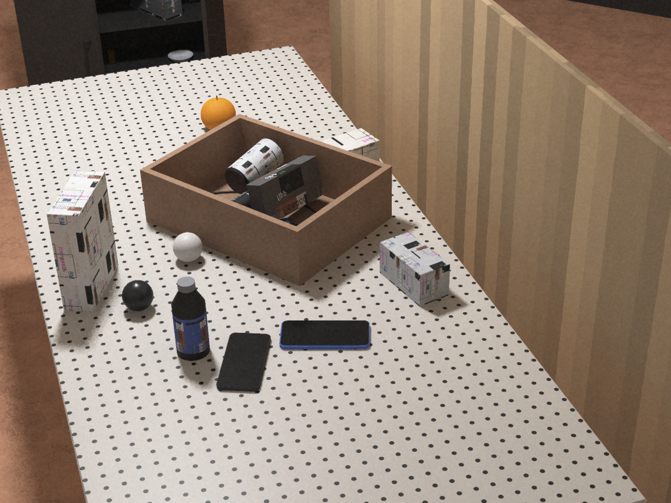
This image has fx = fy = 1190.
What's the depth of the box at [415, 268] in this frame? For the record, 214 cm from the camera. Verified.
214 cm.
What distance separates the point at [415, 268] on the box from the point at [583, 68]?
Approx. 269 cm.
